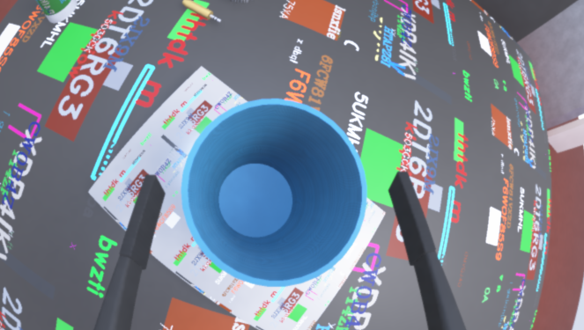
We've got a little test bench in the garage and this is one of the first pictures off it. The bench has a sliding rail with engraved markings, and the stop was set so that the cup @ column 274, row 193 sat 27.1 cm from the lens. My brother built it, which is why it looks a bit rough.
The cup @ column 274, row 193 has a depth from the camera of 27.1 cm.
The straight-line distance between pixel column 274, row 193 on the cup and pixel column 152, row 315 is 20.2 cm.
